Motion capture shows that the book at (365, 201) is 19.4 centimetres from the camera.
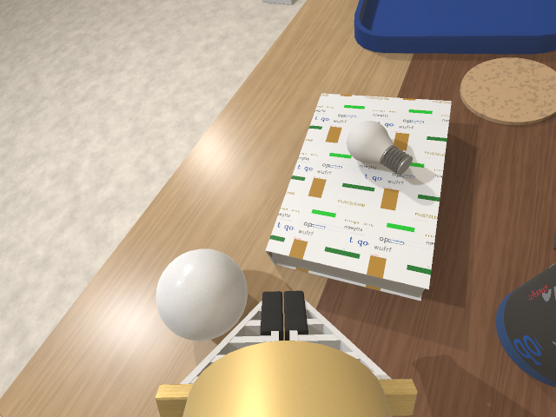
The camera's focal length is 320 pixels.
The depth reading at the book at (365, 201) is 19.4 centimetres.
